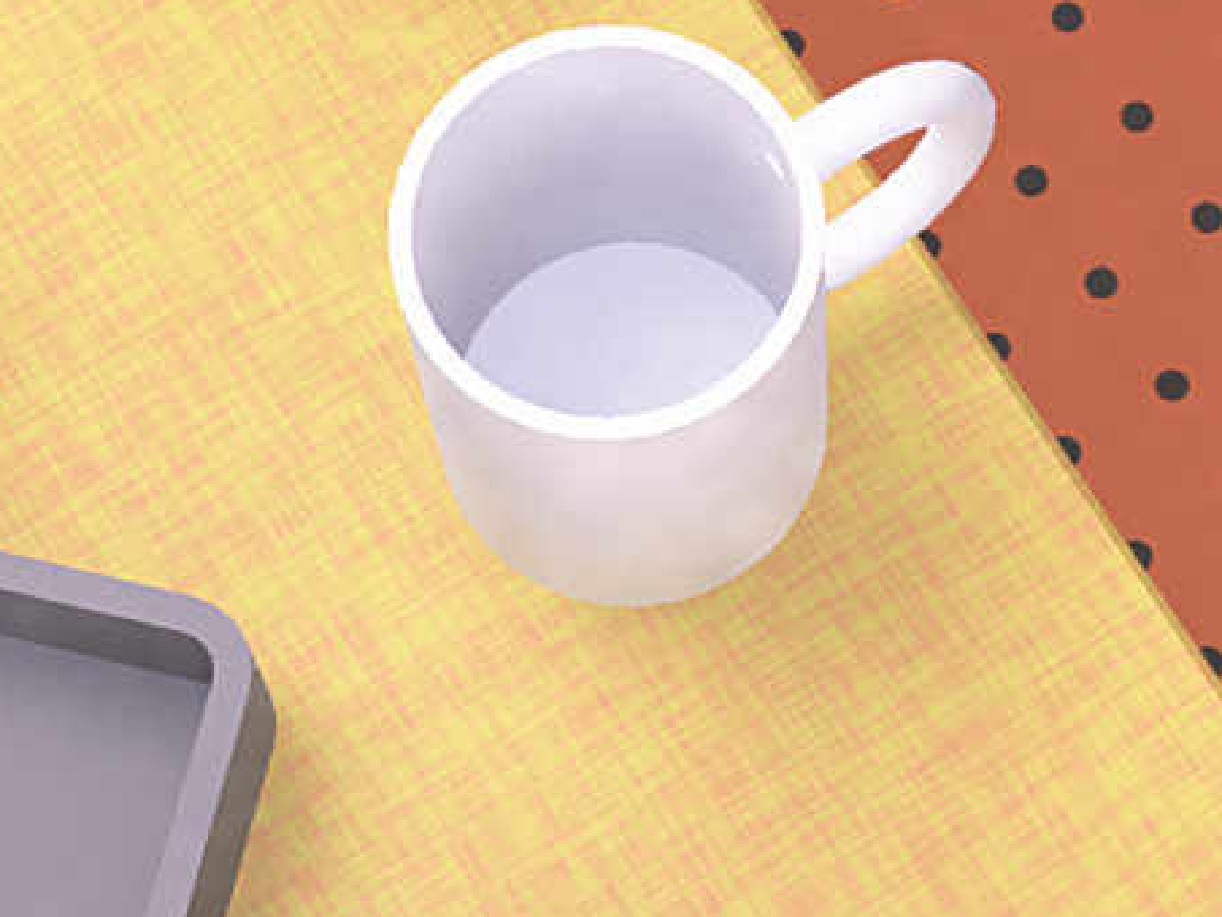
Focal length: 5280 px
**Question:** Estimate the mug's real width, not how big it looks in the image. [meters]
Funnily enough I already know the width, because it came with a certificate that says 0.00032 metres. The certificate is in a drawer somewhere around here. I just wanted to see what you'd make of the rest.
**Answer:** That 0.00032 metres doesn't fit this picture. I'd estimate 0.073 metres.

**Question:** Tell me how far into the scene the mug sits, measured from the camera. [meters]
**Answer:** 0.884 metres.

